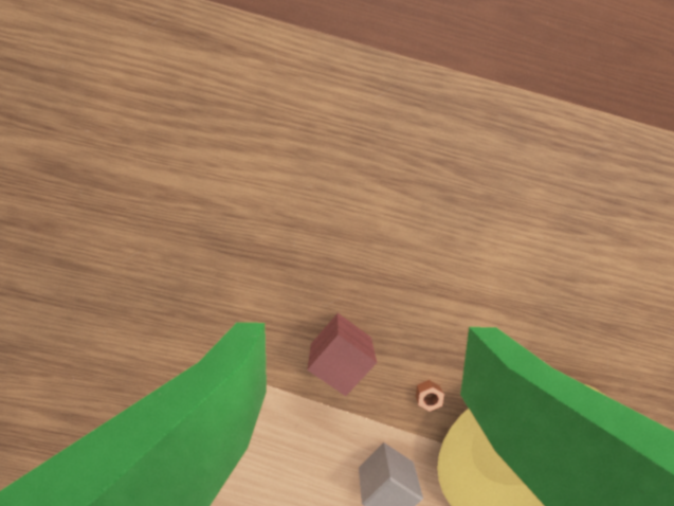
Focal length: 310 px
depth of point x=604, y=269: 23.1 centimetres.
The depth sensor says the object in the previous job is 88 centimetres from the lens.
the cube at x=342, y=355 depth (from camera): 20.8 centimetres.
